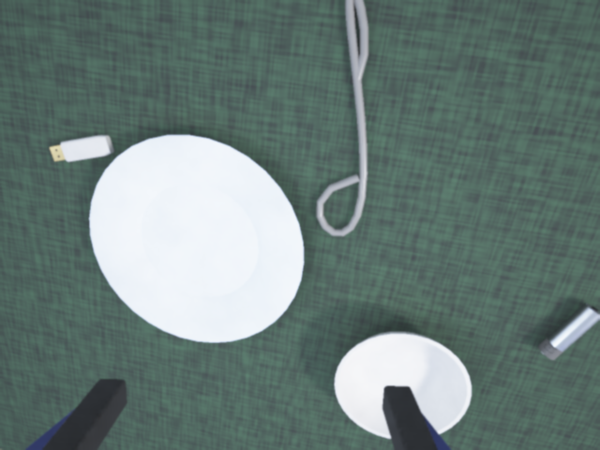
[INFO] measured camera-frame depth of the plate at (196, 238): 35 cm
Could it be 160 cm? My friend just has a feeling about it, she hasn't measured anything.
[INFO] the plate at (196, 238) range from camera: 35 cm
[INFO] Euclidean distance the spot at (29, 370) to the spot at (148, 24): 39 cm
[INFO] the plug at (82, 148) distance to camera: 33 cm
